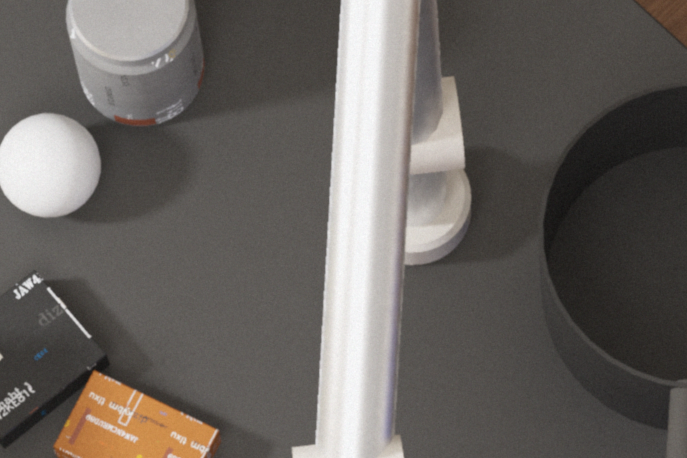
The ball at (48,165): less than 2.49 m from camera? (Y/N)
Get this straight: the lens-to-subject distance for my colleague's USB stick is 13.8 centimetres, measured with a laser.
N
